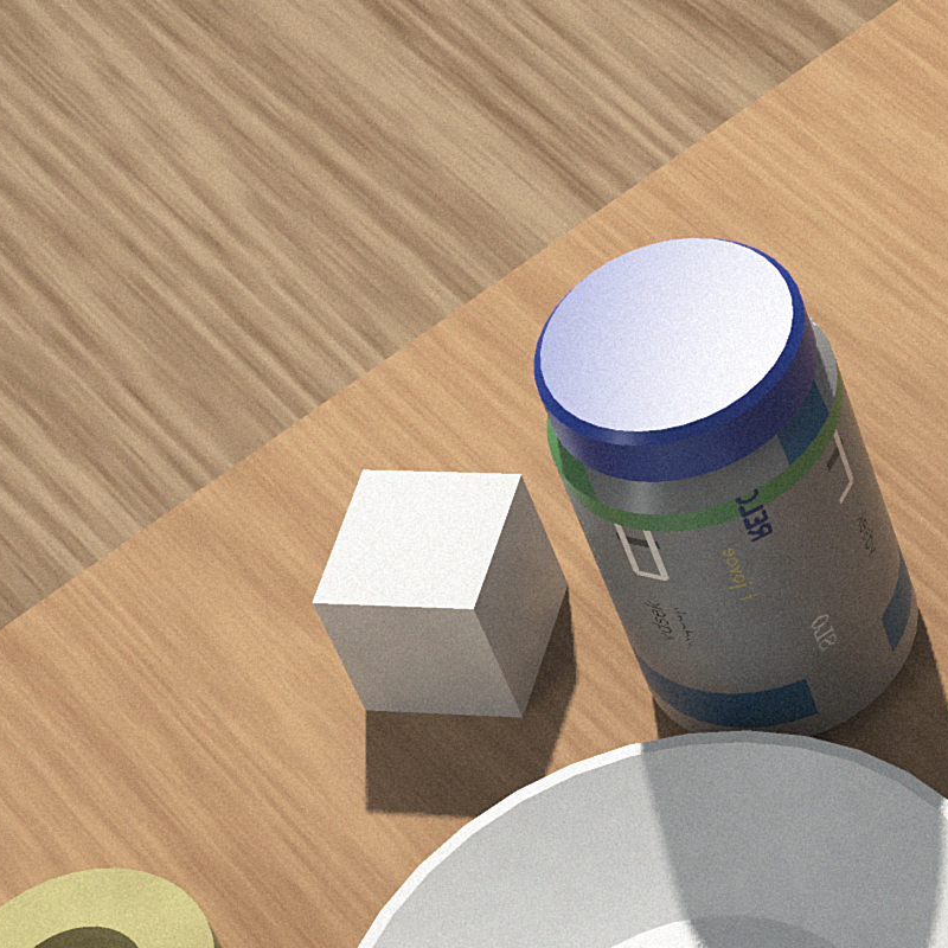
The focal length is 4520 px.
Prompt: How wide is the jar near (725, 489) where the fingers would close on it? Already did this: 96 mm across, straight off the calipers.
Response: 96 mm

